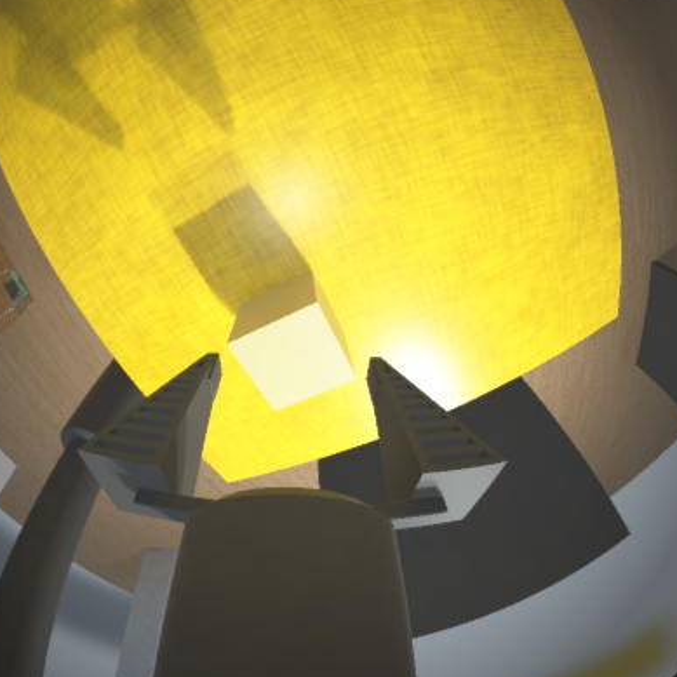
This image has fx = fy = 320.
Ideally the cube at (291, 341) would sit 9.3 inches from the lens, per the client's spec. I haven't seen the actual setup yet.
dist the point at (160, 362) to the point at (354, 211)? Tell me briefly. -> Roughly 8.1 inches.
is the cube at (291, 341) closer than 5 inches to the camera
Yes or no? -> No.
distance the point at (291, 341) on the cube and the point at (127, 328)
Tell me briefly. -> 6.2 inches
